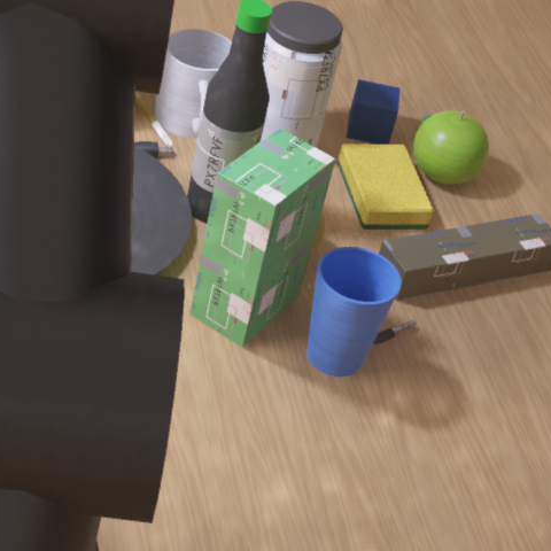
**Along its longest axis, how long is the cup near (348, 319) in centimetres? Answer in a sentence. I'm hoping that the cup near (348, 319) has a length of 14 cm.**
The true length of the cup near (348, 319), not its pixel size, is 11.4 cm.

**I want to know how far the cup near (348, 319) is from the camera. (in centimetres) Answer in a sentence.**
The range from the camera to the cup near (348, 319) is 119.4 cm.

